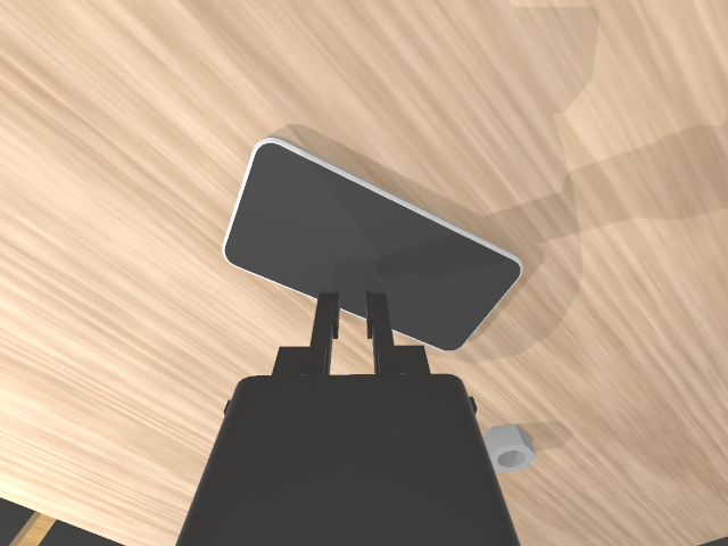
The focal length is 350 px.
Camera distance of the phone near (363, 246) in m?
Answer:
0.185 meters
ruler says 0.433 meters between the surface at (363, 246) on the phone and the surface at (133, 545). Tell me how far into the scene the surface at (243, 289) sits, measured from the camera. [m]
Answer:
0.21 meters
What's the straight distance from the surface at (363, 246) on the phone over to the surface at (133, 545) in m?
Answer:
0.433 meters
